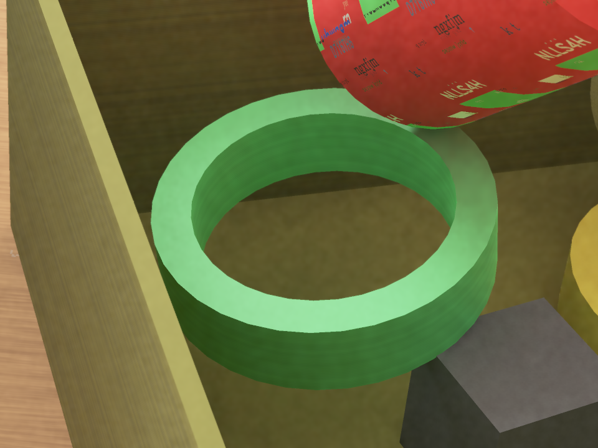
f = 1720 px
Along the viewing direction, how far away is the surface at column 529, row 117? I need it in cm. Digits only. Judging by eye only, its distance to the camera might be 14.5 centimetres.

61.6

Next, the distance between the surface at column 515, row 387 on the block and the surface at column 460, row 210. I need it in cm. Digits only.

5.2

